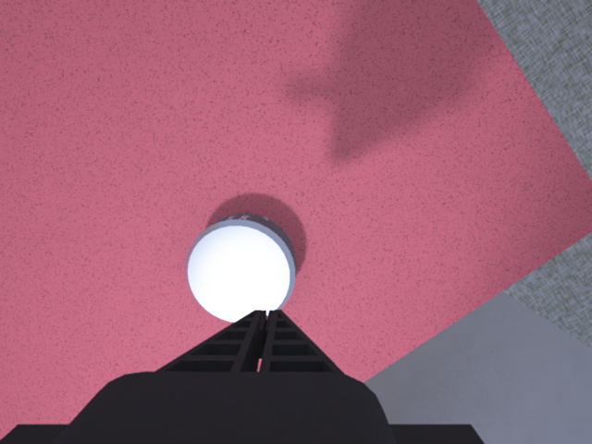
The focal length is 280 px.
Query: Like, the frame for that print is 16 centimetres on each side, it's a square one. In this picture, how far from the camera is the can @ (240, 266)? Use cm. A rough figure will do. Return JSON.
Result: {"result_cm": 21}
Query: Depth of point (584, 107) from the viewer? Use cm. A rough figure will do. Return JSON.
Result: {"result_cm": 81}
